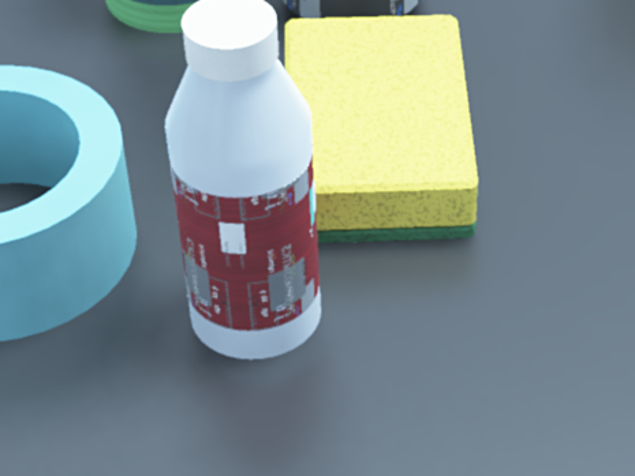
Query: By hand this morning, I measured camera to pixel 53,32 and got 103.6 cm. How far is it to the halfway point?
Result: 51.8 cm
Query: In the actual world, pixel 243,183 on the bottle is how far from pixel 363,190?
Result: Around 13 cm
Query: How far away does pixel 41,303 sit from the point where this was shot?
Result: Around 82.6 cm
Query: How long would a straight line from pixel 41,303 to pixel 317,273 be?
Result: Around 14.2 cm
